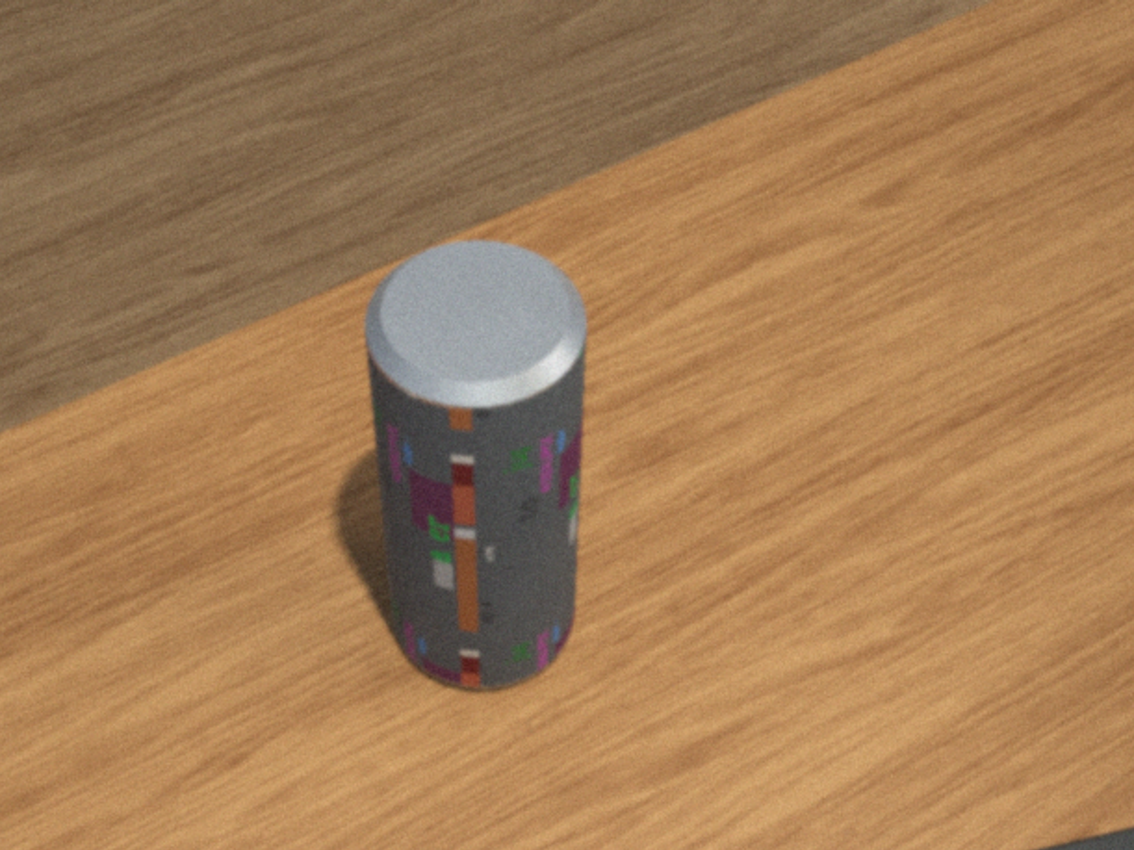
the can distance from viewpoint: 0.461 meters
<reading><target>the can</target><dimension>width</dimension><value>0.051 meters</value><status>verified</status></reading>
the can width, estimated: 0.051 meters
